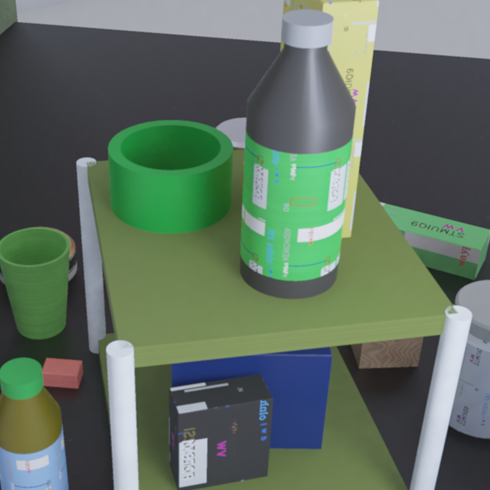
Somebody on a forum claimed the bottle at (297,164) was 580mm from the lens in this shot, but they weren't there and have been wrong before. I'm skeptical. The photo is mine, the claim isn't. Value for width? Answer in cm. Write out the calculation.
Depth: about 56.3 cm
Opposite edges: (245, 148), (350, 159)
Size in pixels = sqrt((350 - 245)^2 + (159 - 148)^2) = 106 px
Focal length: about 910 px
Actual size = depth * size in pixels / focal length = 56.3 * 106 / 910 = 6.6 cm
